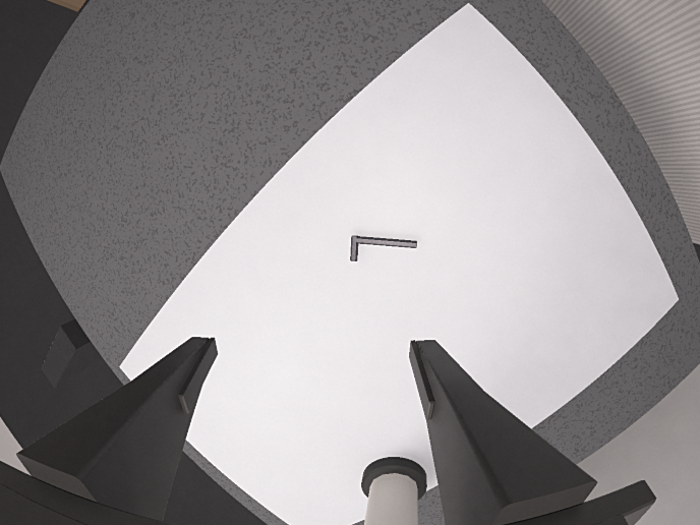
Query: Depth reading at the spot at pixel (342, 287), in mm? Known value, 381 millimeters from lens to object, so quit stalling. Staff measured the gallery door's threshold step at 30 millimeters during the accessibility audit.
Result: 381
